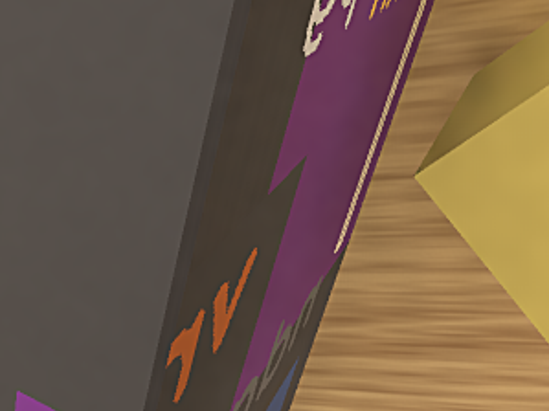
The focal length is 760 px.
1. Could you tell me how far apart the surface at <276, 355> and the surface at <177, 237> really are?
Approx. 0.066 meters
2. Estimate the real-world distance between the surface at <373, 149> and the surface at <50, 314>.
Approx. 0.074 meters
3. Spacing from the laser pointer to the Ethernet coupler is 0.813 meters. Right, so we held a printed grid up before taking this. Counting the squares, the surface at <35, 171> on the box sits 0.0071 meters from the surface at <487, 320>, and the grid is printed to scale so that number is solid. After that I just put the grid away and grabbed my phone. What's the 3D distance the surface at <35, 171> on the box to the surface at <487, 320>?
It looks closer to 0.106 meters, so I'd double-check that 0.0071 meters.
